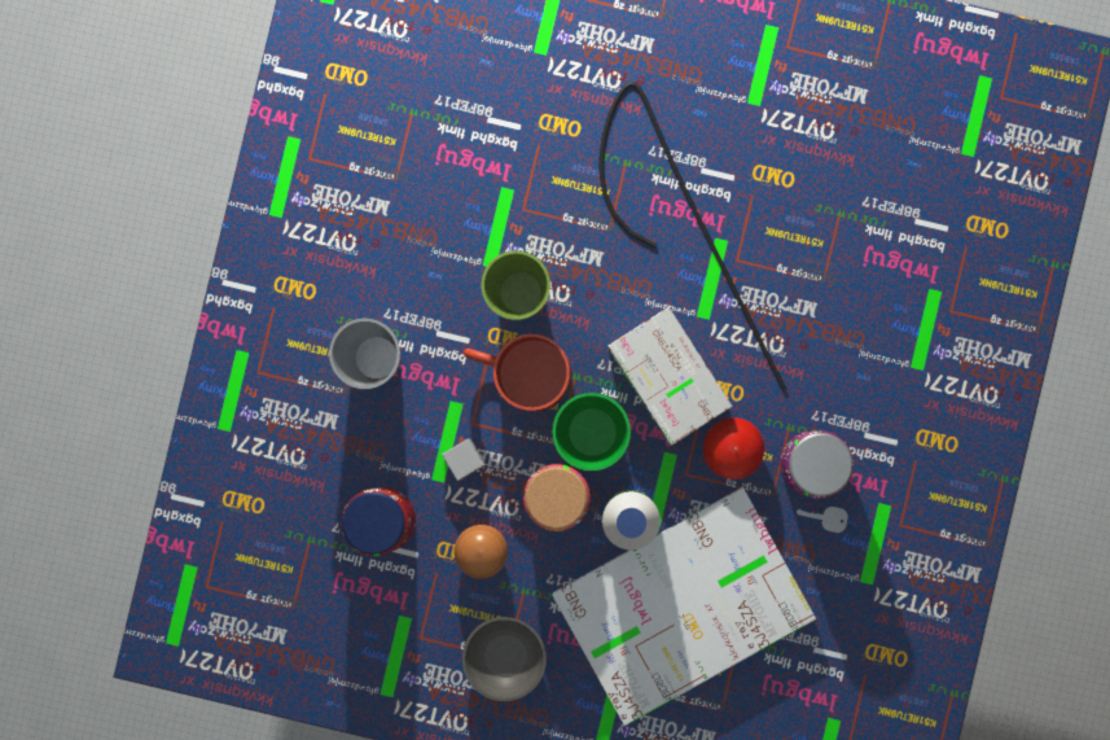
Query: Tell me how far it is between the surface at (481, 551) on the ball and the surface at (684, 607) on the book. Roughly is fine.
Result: 22 centimetres
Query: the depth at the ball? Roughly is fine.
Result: 214 centimetres
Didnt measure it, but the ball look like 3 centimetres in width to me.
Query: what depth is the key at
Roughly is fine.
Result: 220 centimetres
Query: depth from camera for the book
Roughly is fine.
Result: 217 centimetres
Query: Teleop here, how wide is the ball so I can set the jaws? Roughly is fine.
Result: 5 centimetres
